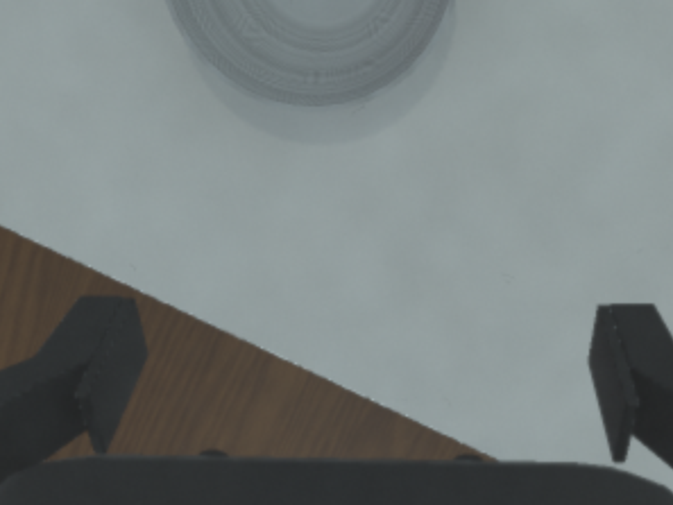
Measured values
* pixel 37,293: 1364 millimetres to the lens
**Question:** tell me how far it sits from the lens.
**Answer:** 1364 millimetres

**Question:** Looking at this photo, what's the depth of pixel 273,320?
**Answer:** 483 millimetres

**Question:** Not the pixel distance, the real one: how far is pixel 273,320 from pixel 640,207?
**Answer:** 227 millimetres

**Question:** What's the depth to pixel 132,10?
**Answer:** 433 millimetres

